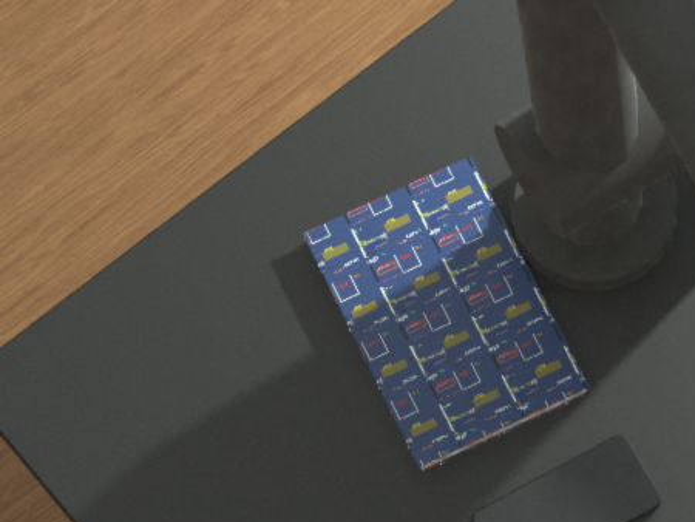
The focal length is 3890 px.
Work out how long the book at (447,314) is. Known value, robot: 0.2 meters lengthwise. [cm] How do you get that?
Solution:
Real span ≈ 20.0 cm, as given
There's nothing to calculate: the length is 20.0 cm.
